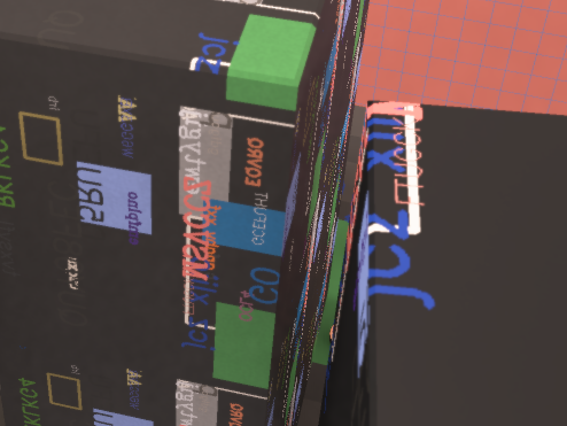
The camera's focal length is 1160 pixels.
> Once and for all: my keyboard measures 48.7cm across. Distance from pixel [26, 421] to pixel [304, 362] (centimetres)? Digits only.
11.7
